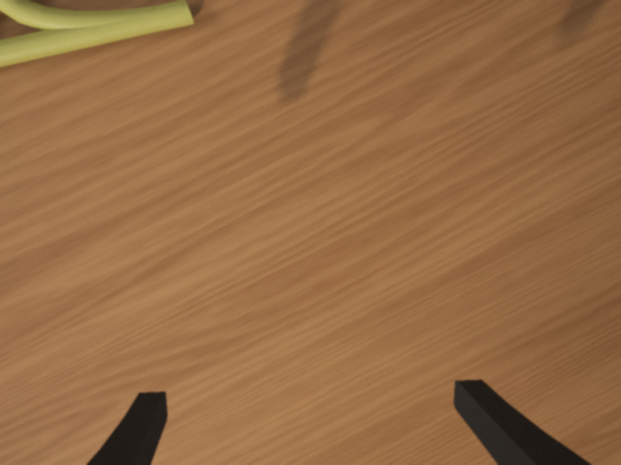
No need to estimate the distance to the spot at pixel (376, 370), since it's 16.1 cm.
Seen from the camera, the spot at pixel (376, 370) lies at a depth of 16.1 cm.
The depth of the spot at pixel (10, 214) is 11.4 cm.
